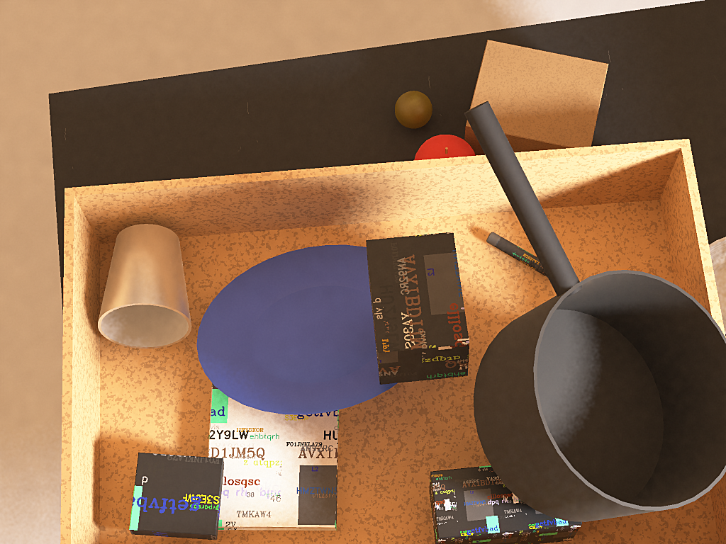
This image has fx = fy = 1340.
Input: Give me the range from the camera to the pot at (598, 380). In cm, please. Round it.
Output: 121
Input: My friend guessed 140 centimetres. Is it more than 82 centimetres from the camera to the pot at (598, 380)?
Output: yes
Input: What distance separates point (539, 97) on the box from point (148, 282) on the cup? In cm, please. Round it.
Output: 44
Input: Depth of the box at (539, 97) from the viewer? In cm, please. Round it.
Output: 136
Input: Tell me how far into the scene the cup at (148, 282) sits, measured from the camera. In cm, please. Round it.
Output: 128
